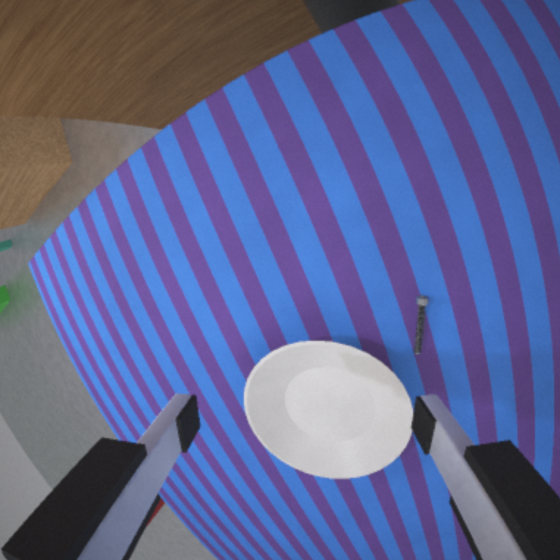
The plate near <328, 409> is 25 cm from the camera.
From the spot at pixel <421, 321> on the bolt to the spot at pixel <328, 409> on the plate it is 10.6 cm.
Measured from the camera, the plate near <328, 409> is 25 cm away.
